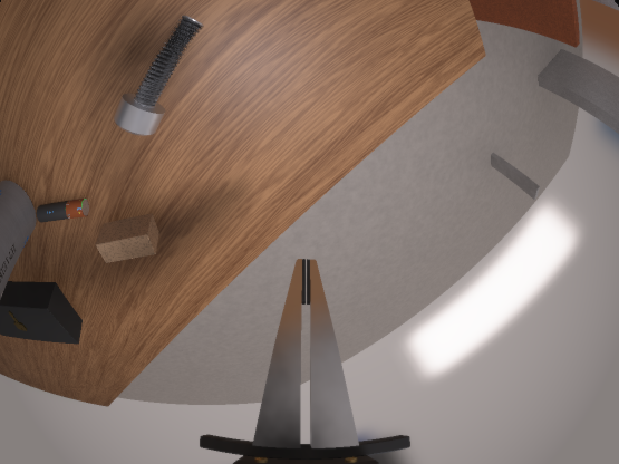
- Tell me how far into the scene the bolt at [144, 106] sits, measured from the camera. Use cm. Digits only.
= 12.6
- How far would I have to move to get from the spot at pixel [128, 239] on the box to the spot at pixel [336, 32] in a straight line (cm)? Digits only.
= 26.2
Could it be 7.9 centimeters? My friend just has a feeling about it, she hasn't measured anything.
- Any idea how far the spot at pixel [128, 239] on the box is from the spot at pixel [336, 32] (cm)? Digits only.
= 26.2
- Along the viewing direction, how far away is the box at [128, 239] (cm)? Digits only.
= 17.9
